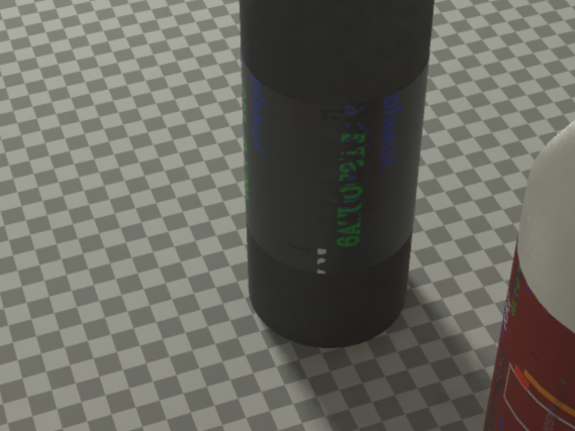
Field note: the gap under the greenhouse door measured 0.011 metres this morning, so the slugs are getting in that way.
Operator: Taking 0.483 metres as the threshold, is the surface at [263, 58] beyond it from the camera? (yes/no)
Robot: no
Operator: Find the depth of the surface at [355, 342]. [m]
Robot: 0.461 metres from the camera.
